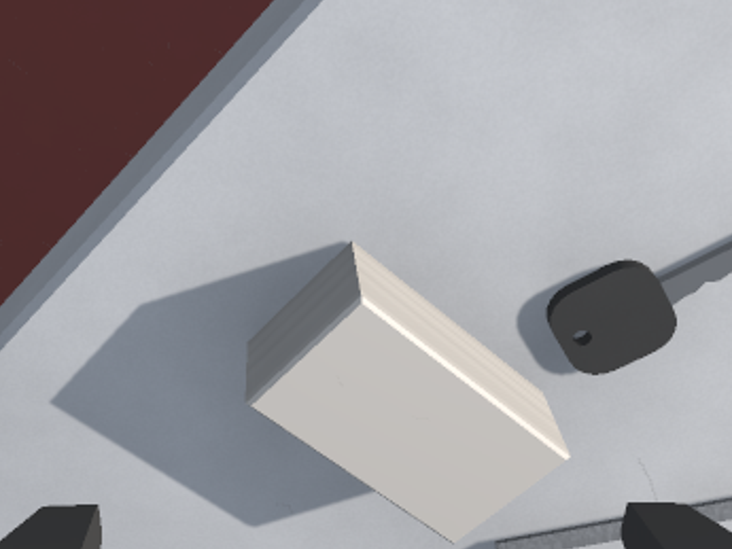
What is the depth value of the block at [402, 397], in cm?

17.2

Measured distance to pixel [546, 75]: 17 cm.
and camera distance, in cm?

17

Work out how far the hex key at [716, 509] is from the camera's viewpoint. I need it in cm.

22.6

